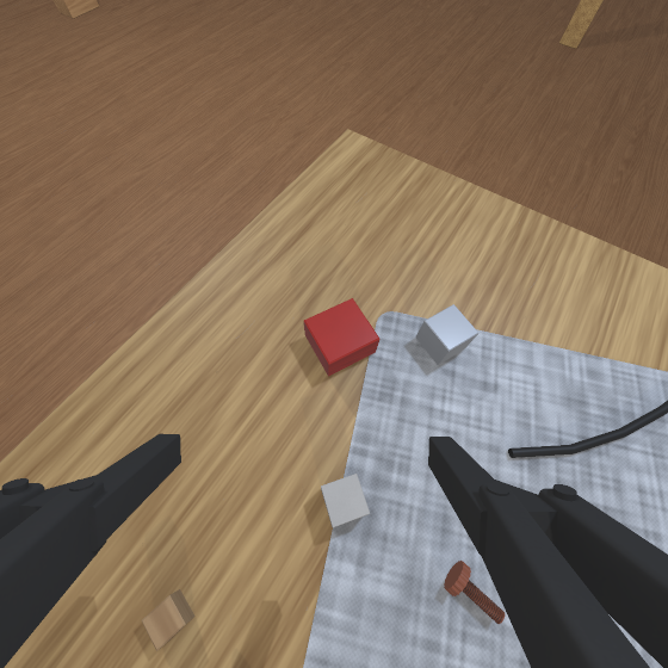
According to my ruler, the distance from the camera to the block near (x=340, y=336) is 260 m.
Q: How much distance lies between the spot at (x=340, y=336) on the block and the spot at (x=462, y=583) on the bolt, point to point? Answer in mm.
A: 170 mm
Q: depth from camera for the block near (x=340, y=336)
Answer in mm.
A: 260 m can't be right. It looks like about 262 mm.
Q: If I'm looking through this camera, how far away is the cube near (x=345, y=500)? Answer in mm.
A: 215 mm
